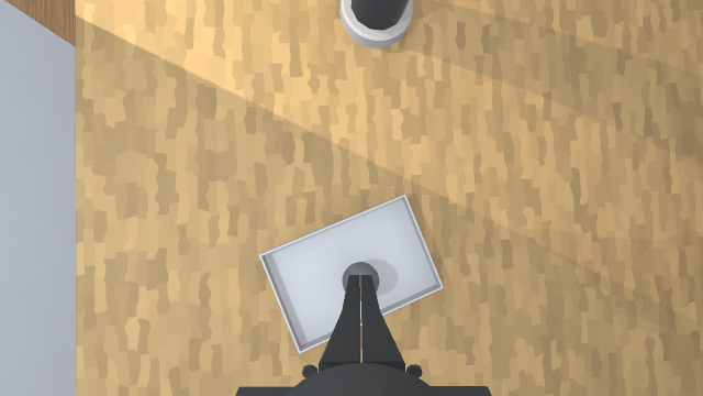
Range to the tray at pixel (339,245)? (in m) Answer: 0.374 metres
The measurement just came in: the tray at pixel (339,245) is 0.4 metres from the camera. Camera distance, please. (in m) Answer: 0.4 metres
